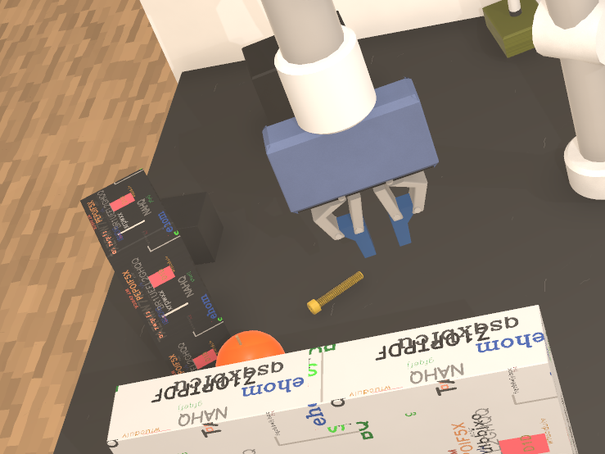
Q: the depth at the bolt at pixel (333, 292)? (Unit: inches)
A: Looks like 44.2 inches.
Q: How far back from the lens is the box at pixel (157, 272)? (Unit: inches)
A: Roughly 40.8 inches.
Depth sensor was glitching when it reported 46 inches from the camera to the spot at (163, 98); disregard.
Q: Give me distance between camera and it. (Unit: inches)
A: Approximately 117.3 inches.
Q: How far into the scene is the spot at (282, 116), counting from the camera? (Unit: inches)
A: Maybe 51.4 inches.
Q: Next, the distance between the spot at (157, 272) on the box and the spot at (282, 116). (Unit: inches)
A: My estimate is 12.8 inches.
